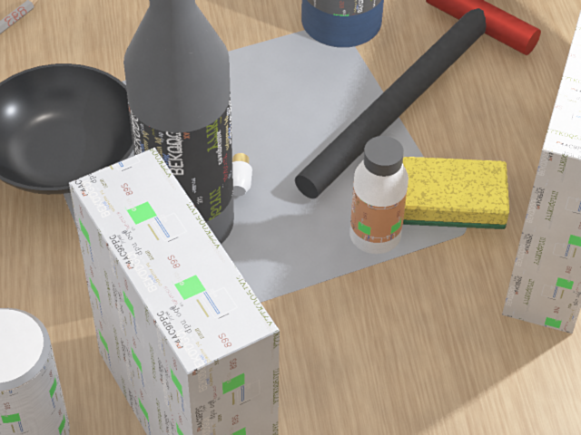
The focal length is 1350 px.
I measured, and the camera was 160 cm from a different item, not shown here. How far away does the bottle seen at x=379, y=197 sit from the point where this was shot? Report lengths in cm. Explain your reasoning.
Physical size ≈ 4.1 cm
Opposite edges: (353, 192), (406, 197)
Size in the image = √((406 - 353)² + (197 - 192)²) = 53 px
Depth = focal length × physical size / size in the image = 1350 × 4.1 / 53 = 104.4 cm
